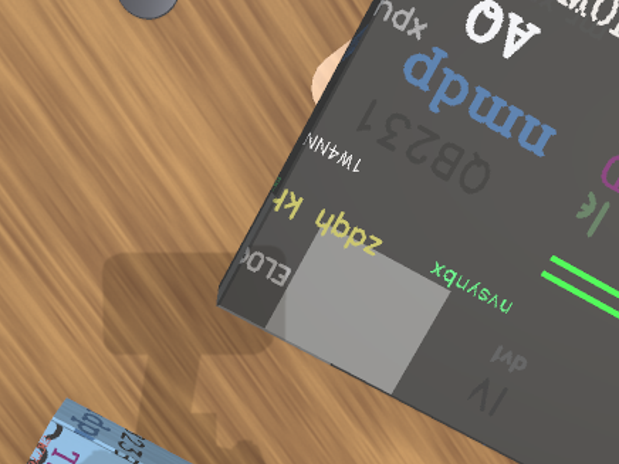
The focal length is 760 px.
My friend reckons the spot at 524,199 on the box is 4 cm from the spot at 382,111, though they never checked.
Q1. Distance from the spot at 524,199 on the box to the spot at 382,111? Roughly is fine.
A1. about 5 cm

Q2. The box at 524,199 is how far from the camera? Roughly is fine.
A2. about 21 cm

